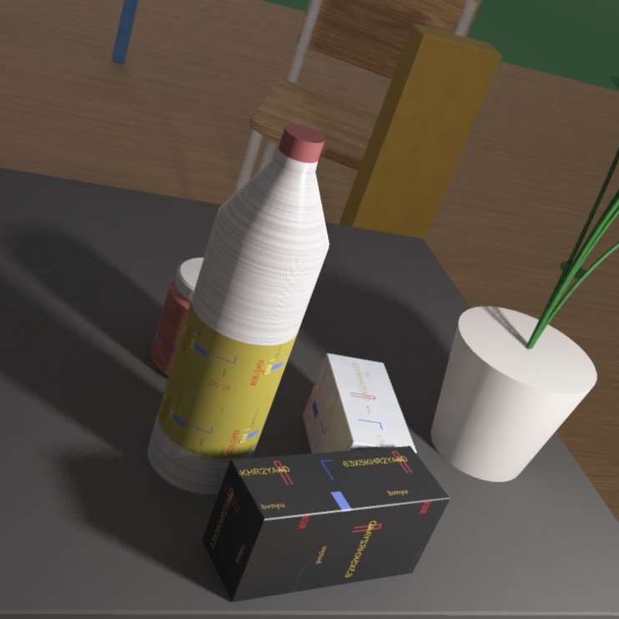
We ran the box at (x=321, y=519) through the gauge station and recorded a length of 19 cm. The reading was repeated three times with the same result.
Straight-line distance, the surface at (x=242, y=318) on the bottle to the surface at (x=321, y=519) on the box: 15.6 cm.
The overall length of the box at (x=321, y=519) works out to 19 cm.
